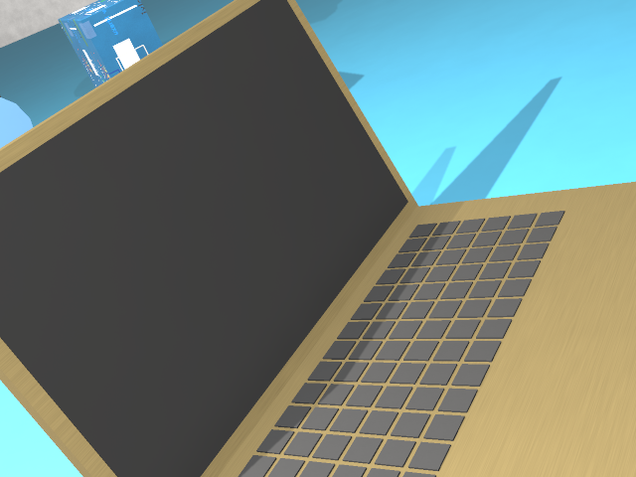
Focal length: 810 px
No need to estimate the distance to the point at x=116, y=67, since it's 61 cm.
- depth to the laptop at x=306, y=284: 40 cm
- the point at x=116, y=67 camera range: 61 cm
